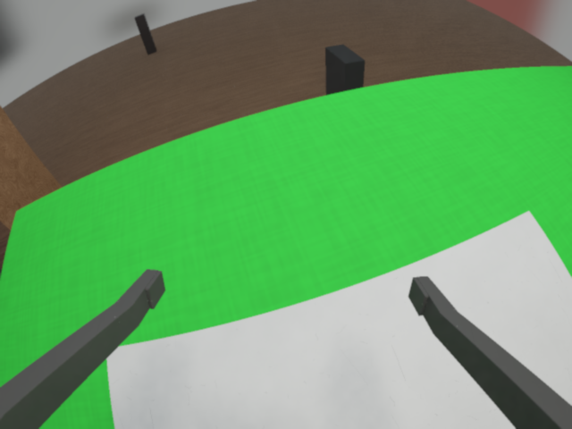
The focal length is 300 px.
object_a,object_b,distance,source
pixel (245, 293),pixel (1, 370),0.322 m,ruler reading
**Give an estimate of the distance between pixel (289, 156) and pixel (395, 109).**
about 0.172 m

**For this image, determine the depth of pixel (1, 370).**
about 0.197 m

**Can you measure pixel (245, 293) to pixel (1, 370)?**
0.322 m

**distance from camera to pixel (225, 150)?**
about 0.352 m

